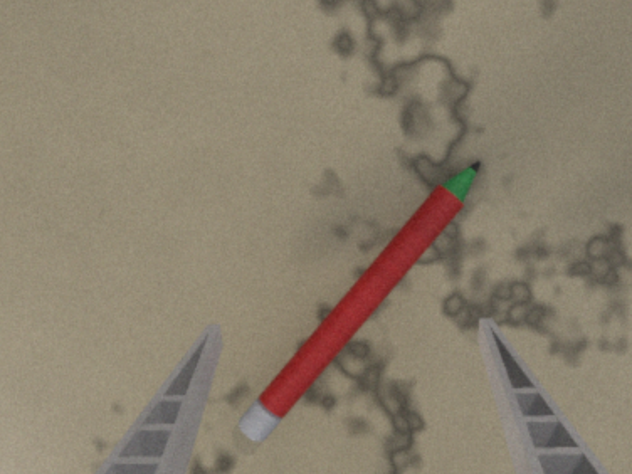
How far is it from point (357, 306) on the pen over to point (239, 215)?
41 mm.
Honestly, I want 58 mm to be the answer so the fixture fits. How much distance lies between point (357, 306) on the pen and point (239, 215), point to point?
41 mm.
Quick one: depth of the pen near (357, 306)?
174 mm.
